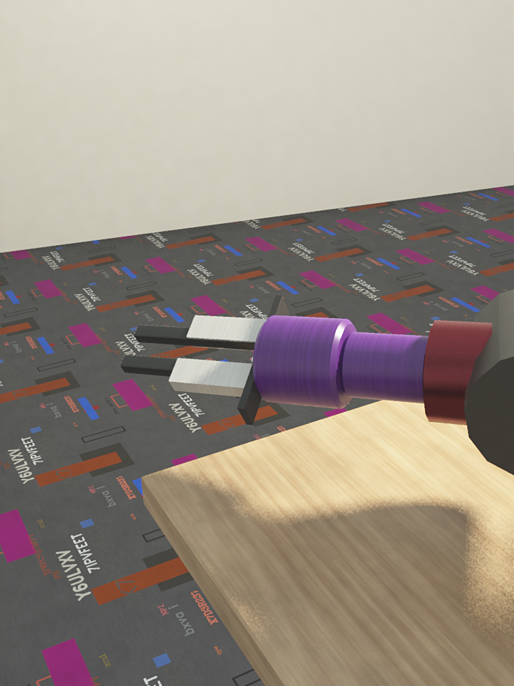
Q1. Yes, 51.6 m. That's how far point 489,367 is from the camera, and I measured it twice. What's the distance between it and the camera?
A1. About 51.6 centimetres, going by the photo. Is 51.6 m a typo?

